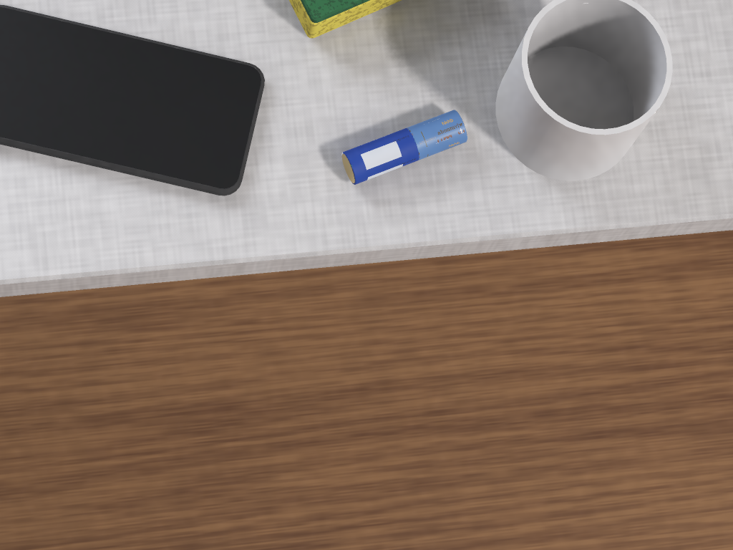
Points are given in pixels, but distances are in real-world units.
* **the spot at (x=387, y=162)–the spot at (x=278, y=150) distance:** 0.2 feet
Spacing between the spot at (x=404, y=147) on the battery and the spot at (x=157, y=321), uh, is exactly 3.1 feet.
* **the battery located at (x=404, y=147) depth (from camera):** 4 feet
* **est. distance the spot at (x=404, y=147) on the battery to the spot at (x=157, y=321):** 3.1 feet
